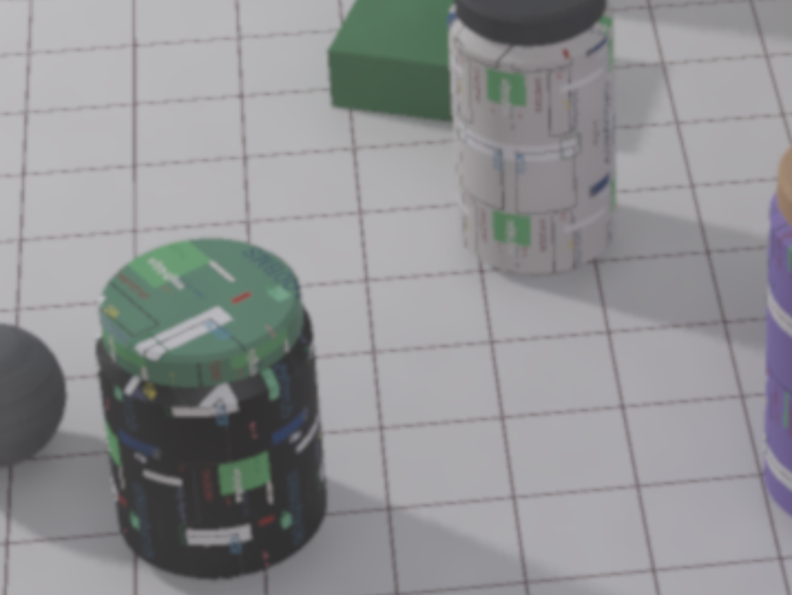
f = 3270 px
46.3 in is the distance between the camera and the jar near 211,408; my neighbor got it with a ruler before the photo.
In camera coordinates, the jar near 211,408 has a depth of 46.3 in.
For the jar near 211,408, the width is 3 in.
